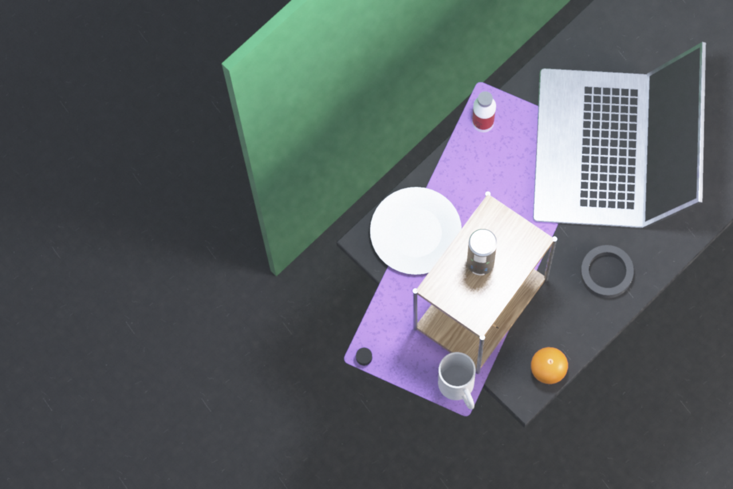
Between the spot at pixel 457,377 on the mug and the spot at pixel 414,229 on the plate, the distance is 0.32 metres.
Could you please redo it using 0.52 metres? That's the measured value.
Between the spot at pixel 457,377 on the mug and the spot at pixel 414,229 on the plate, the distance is 0.52 metres.
